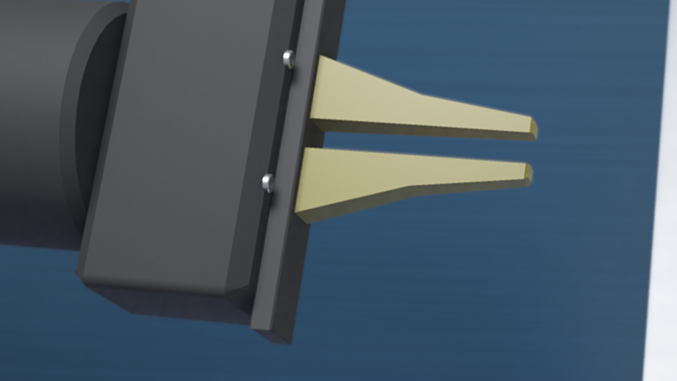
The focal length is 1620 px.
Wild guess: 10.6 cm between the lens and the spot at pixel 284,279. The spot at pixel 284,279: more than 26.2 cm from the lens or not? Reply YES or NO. YES
